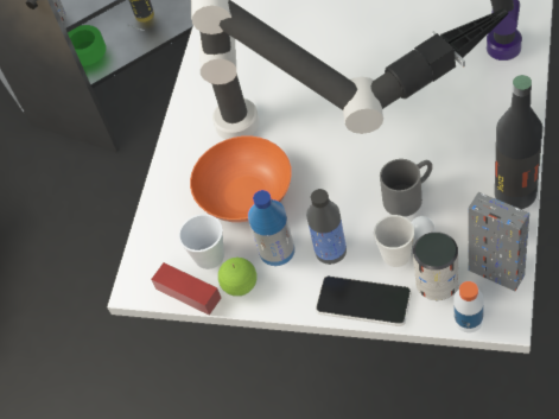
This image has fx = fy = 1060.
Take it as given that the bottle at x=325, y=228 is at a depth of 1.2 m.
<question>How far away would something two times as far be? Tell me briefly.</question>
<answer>Going by the figure you gave, it's 2.4 m.</answer>
